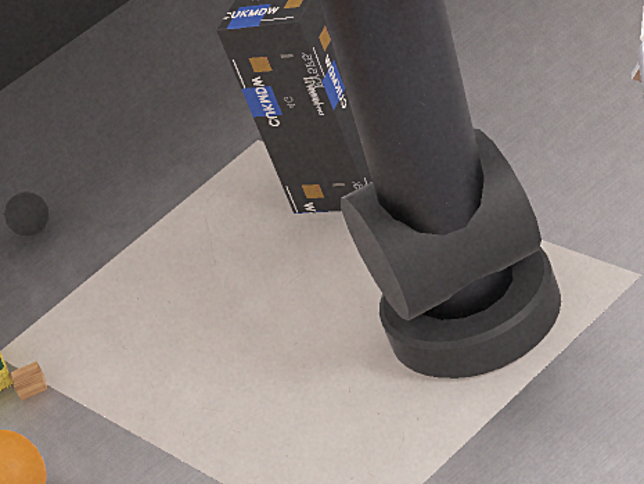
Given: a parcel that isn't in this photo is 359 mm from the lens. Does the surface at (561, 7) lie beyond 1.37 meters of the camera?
yes
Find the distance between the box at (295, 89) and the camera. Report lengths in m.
1.57 meters
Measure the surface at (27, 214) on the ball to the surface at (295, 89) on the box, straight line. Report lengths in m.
0.3 meters
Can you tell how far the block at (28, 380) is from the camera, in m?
1.58 meters
